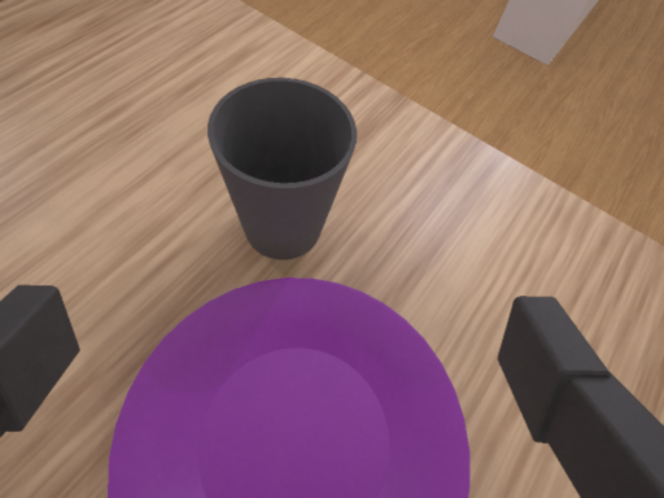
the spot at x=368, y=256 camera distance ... 31.6 centimetres
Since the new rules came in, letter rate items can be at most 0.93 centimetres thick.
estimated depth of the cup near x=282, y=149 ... 29.4 centimetres
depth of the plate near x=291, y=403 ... 25.7 centimetres
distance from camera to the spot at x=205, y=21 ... 42.6 centimetres
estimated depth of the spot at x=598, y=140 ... 141.7 centimetres
